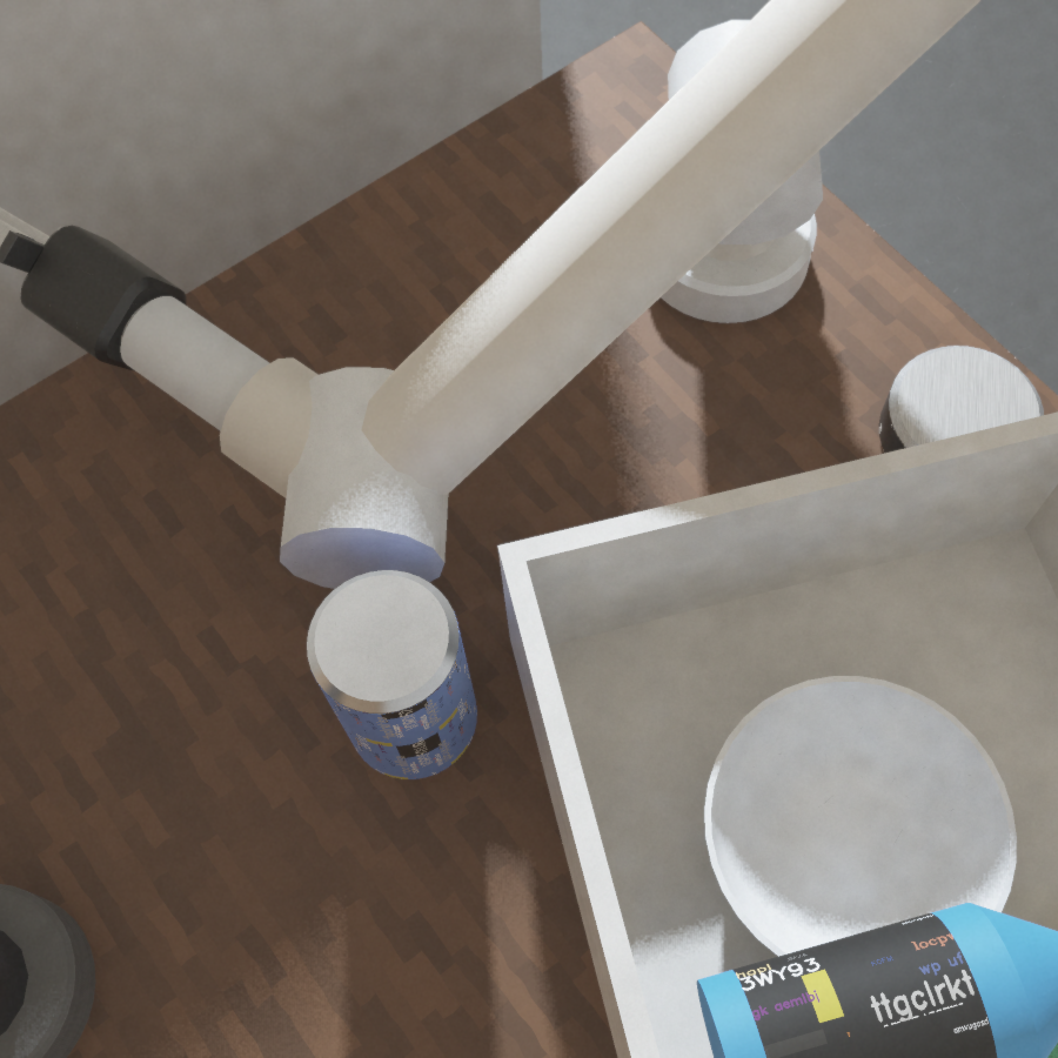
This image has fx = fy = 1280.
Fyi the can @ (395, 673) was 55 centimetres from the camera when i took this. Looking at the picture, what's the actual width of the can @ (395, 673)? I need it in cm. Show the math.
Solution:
Distance ≈ 55.0 cm (given)
Edge pixels: (333, 709), (460, 639)
Size in the image = √((460 - 333)² + (709 - 639)²) = 145 px
True size = distance × size in the image / focal length = 55.0 × 145 / 1280 = 6.2 cm
